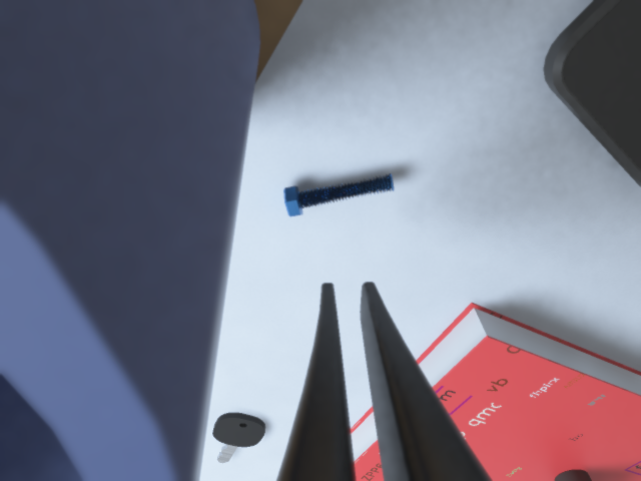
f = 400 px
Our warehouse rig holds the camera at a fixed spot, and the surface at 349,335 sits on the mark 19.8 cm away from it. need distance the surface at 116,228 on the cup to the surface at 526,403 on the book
Straight line: 22.5 cm.

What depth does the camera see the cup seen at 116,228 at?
The camera is 1.3 cm from the cup seen at 116,228.

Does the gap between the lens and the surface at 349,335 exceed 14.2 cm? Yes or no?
yes

